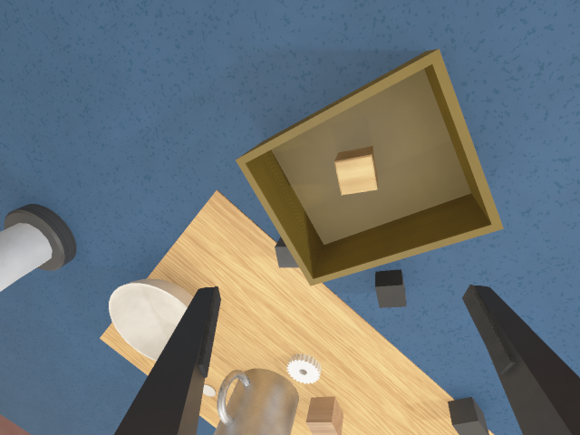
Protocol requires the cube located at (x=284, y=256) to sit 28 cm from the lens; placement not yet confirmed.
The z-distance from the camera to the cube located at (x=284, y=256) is 31.5 cm.
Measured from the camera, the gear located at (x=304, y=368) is 39.8 cm away.
